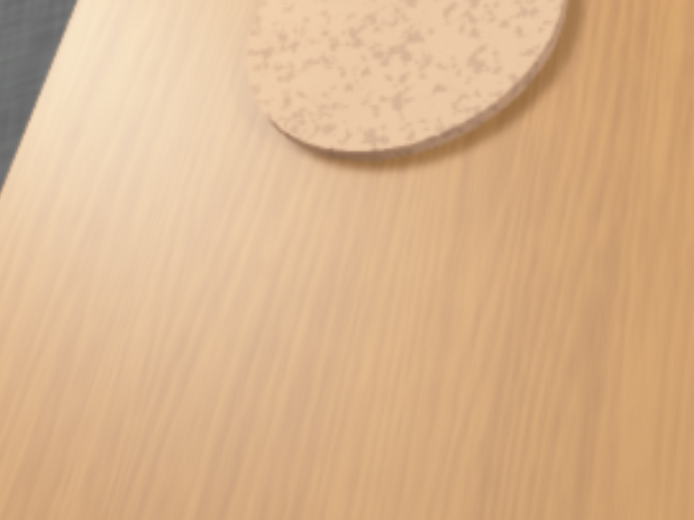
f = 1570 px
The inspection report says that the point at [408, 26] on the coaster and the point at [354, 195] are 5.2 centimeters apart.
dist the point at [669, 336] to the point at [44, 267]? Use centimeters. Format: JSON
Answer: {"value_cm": 17.1}
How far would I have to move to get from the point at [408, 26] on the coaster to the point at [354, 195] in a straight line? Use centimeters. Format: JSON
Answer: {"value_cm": 5.2}
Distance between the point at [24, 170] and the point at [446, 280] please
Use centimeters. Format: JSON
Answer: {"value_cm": 13.8}
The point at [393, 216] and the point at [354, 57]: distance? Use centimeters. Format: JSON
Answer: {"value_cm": 5.3}
